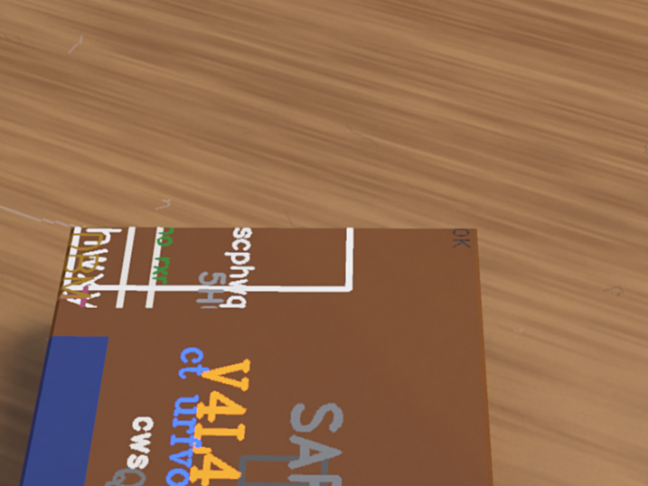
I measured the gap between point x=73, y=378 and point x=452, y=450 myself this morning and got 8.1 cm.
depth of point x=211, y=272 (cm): 33.6
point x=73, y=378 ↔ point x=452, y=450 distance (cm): 8.1
